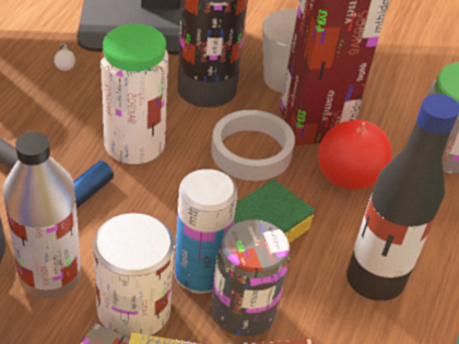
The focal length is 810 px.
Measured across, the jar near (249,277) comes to 6 cm.
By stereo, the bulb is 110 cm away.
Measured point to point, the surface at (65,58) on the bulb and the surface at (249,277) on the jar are 48 cm apart.
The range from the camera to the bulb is 110 cm.
